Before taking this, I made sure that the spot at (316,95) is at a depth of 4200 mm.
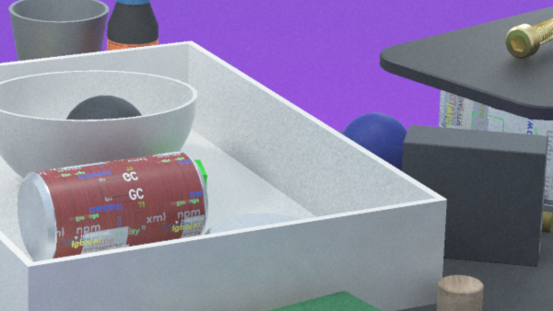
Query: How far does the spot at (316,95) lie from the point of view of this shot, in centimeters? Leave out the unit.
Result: 420
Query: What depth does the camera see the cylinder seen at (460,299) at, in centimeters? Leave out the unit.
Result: 144
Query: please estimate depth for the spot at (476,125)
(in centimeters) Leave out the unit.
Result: 166
